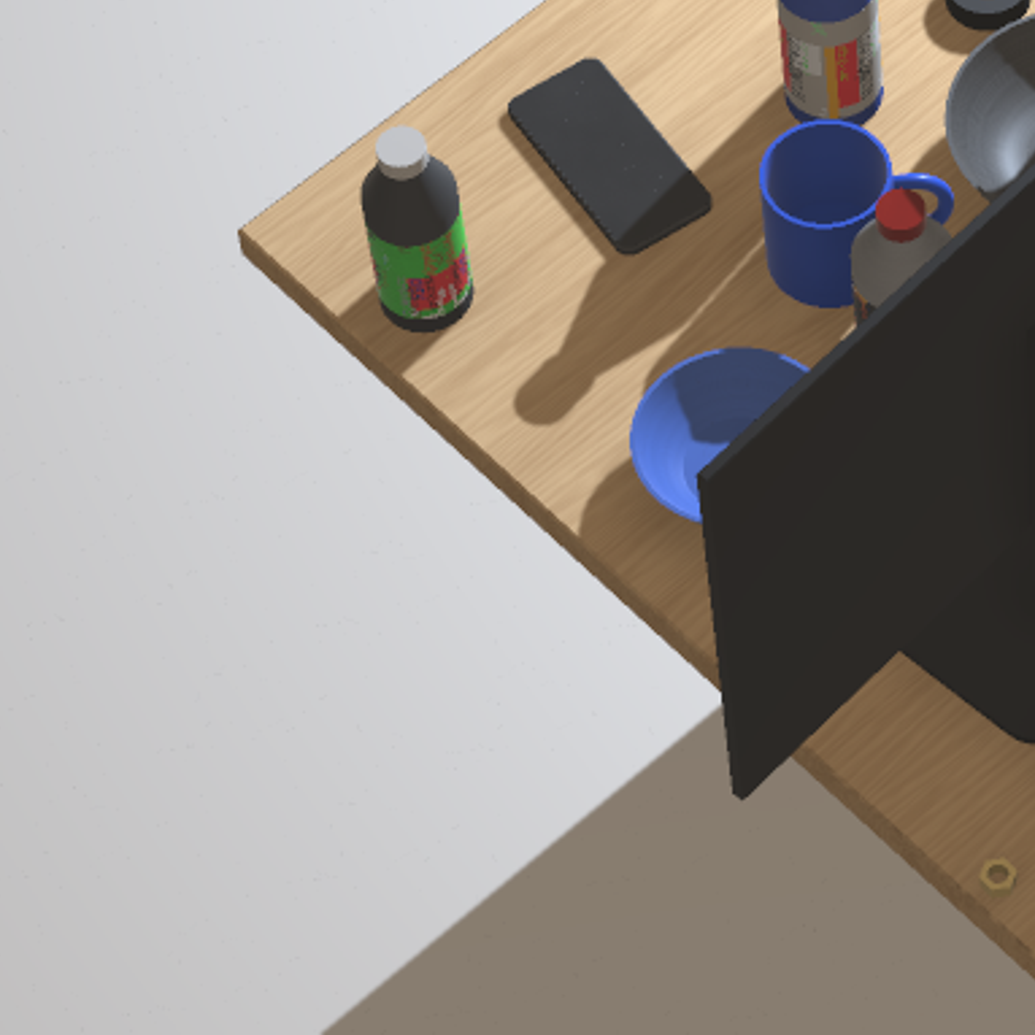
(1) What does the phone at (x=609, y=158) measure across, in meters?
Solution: Roughly 0.07m.
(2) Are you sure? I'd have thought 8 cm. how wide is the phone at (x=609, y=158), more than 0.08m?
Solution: No.
